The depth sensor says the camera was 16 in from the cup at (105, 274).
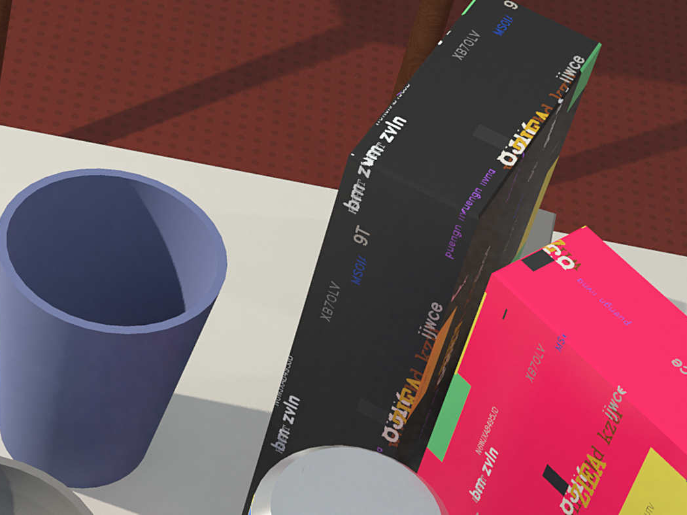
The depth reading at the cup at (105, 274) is 16 in.
